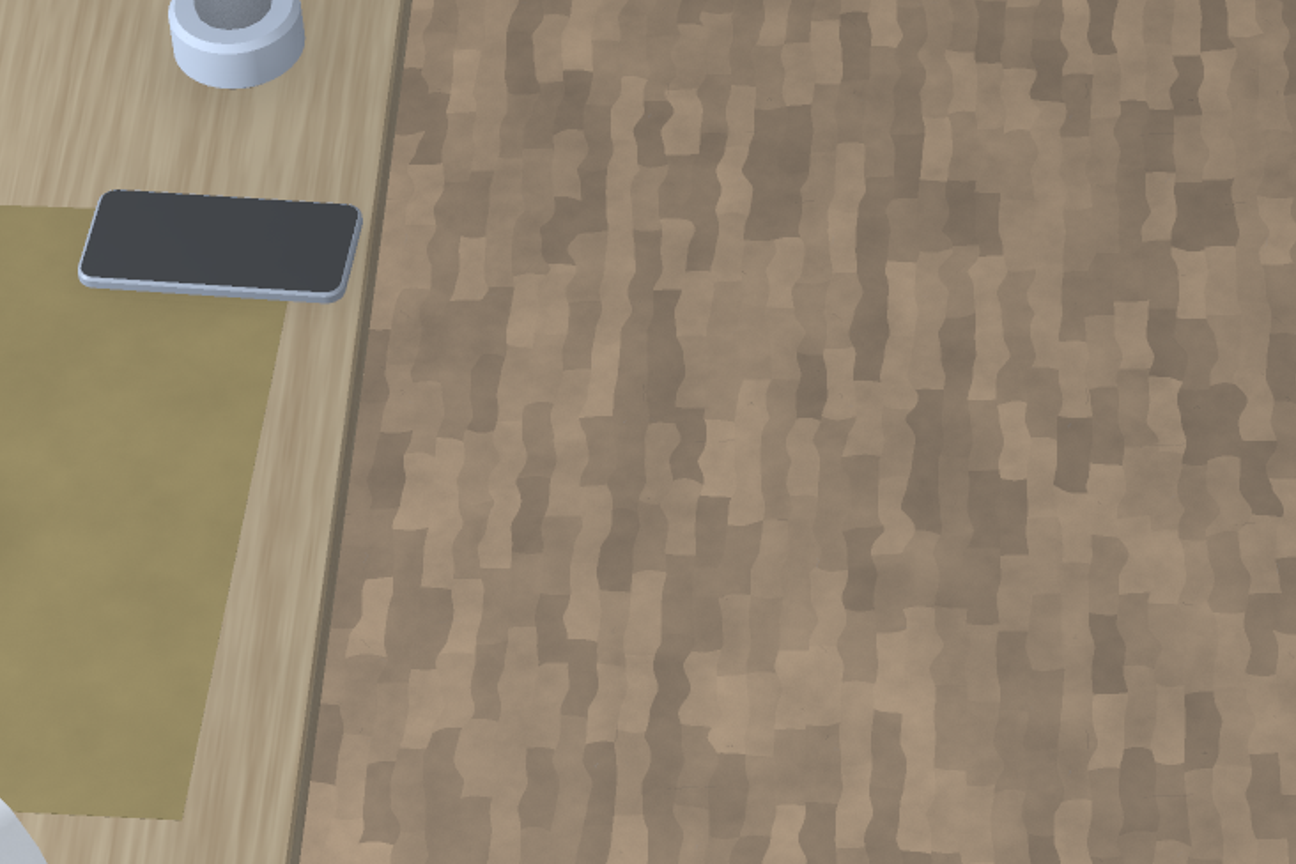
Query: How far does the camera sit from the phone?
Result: 2.93 metres
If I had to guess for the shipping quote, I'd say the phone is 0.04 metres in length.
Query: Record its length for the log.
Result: 0.15 metres
